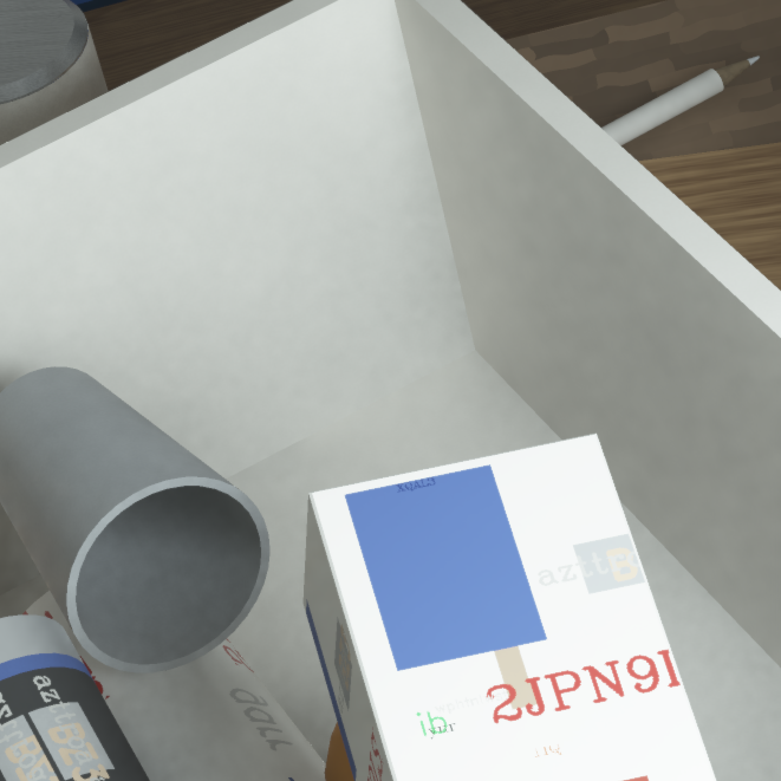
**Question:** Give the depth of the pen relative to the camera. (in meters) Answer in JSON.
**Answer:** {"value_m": 1.395}

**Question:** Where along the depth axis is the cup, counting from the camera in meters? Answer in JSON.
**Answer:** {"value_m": 1.181}

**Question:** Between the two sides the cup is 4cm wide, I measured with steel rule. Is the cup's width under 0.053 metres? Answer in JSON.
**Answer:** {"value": true}

